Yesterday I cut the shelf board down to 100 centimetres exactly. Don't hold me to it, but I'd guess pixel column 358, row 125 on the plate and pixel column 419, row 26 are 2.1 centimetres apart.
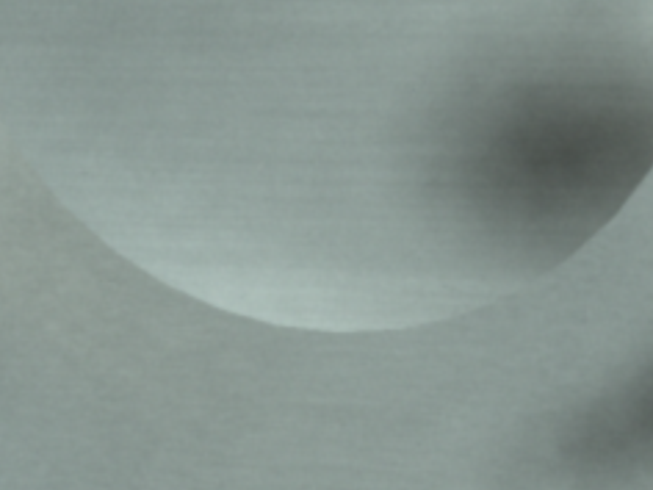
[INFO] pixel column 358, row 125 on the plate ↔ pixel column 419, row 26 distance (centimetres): 1.8
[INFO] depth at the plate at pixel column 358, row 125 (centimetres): 16.7
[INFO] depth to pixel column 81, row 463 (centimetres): 18.4
